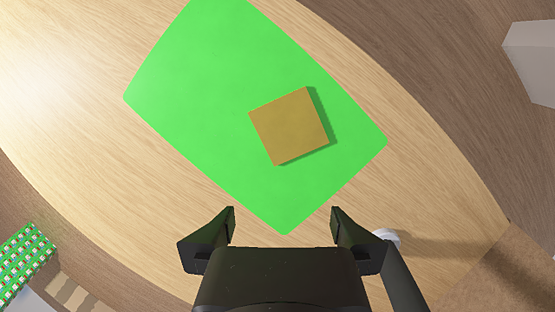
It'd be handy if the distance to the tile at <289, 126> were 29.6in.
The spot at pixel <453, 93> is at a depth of 45.7in.
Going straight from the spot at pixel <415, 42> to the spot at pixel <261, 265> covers 55.2in.
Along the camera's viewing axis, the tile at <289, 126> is 16.3in out.
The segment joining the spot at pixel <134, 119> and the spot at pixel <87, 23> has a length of 9.6in.
